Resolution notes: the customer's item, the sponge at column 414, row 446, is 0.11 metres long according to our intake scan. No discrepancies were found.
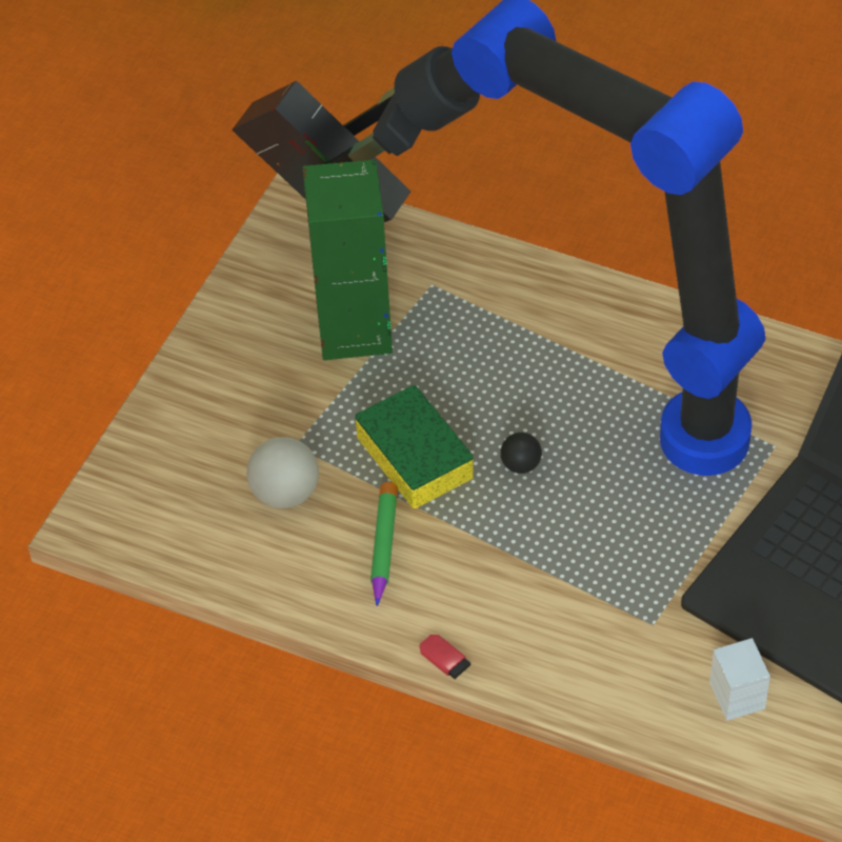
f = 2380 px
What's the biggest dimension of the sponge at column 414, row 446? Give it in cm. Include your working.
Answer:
True size = 11.0 cm (given)
So the length is 11.0 cm.
